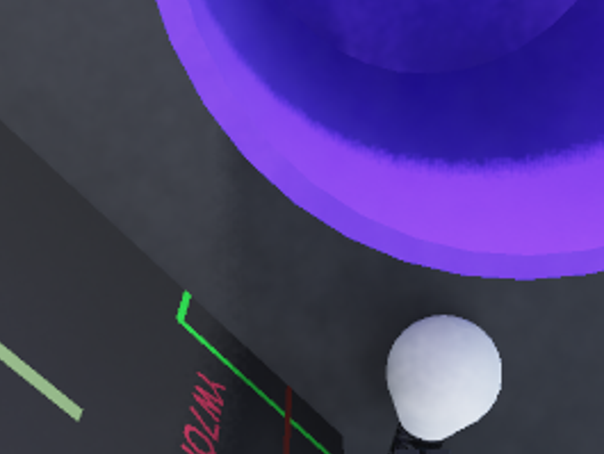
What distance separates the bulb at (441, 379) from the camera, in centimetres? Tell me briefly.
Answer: I'd say 19 cm.
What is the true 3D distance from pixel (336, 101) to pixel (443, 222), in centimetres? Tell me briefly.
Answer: Just about 4.2 cm.
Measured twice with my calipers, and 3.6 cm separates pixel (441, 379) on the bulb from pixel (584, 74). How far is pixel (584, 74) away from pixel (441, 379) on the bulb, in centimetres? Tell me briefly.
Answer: From what you told me, 3.6 cm.
